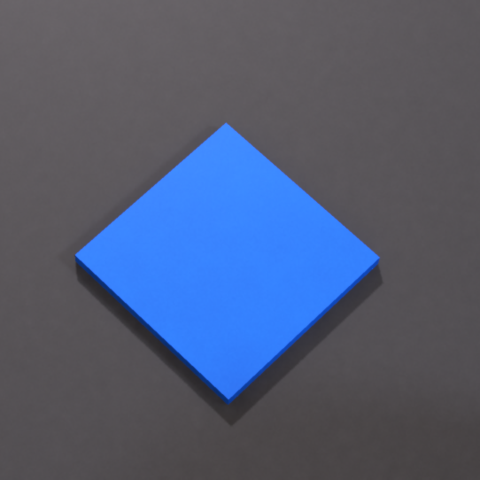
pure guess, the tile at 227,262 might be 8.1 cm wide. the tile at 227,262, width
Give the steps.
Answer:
Distance from the camera ≈ 47.5 cm
Opposite edges: (152, 188), (305, 332)
Size in pixels = √((305 − 152)² + (332 − 188)²) = 210 px
Focal length ≈ 1900 px
Actual size = distance from the camera × size in pixels ÷ focal length = 47.5 × 210 ÷ 1900 = 5.2 cm
